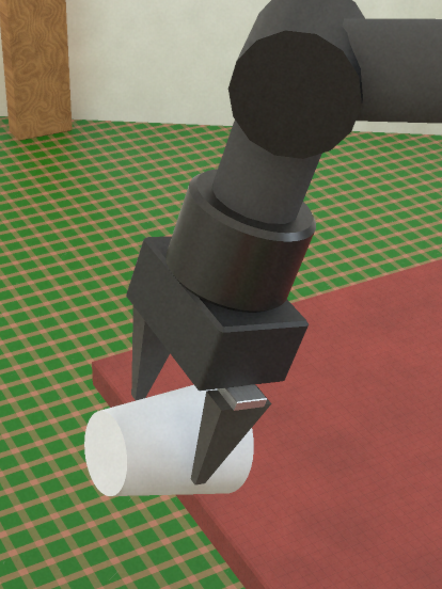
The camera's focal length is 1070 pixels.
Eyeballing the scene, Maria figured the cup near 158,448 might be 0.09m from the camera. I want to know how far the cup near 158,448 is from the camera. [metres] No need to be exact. 0.59
